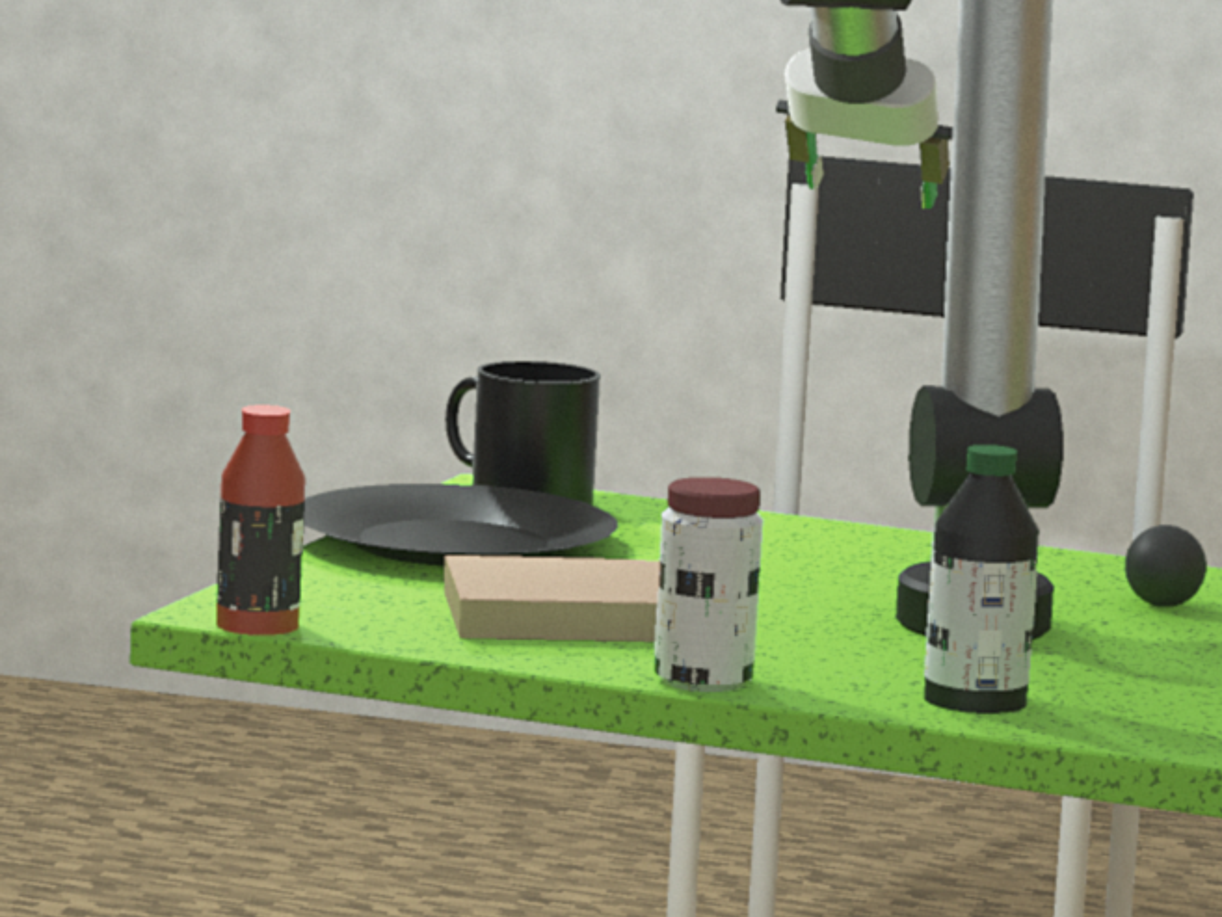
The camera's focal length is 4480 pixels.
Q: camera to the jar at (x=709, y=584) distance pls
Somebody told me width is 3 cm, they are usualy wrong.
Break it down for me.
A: Physical span ≈ 6.2 cm
Endpoints: (658, 581), (758, 587)
Apparent span = √((758 − 658)² + (587 − 581)²) = 100 px
Distance from the camera = focal length × physical span / apparent span = 4480 × 6.2 / 100 = 277.8 cm
